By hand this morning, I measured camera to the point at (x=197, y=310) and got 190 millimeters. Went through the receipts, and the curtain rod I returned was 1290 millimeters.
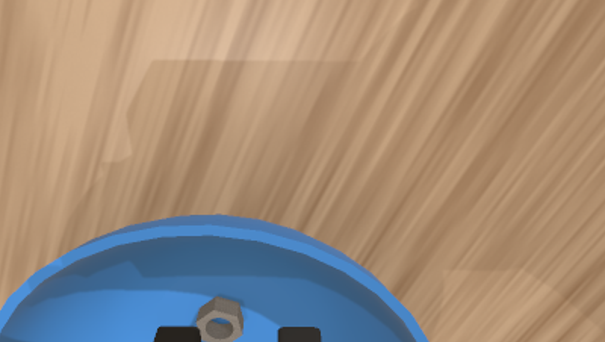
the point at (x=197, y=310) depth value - 190 millimeters
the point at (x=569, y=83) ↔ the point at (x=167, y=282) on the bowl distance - 168 millimeters
